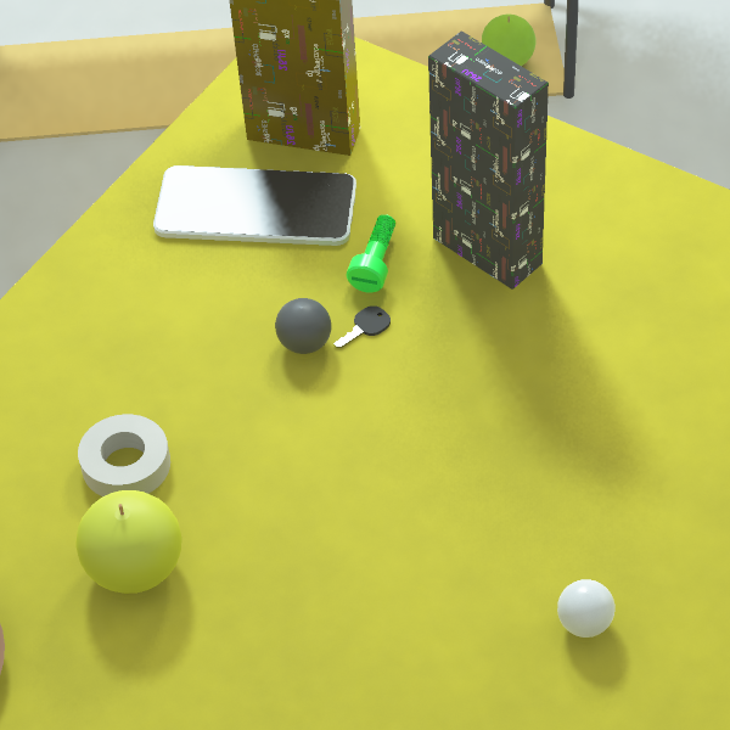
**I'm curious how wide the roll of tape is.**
about 0.06 meters

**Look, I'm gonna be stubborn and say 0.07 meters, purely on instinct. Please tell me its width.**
about 0.06 meters

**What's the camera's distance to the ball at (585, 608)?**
about 1.39 meters

